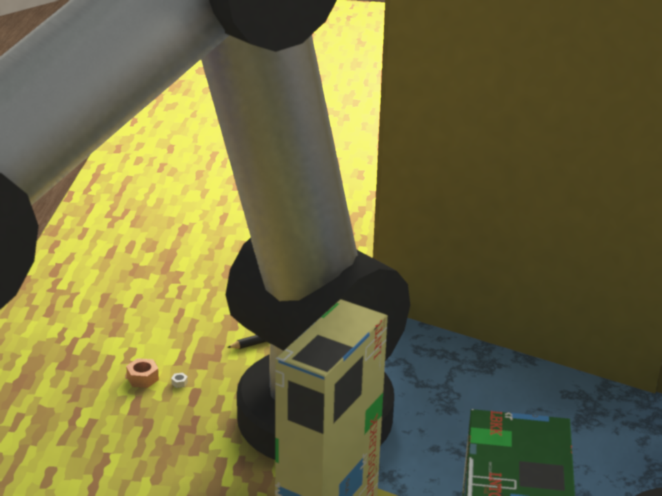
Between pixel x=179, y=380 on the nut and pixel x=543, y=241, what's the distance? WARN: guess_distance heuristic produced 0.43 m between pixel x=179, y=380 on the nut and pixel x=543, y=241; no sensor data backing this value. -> 0.352 m
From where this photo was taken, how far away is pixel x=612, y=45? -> 0.997 m
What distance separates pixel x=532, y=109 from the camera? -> 1.057 m
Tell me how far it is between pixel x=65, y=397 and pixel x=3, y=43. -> 3.497 m
